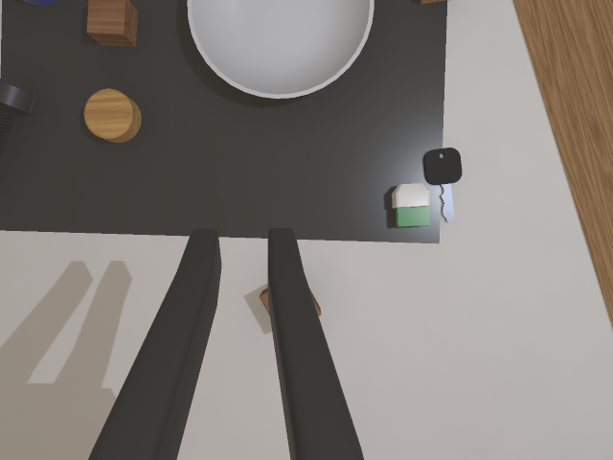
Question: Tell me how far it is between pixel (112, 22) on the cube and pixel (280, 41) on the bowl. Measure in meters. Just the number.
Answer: 0.122

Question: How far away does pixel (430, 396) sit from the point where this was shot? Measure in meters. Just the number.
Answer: 0.385

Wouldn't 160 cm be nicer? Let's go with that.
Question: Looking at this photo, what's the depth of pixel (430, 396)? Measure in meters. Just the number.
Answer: 0.385

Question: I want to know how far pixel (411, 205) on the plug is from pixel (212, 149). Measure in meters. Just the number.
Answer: 0.156

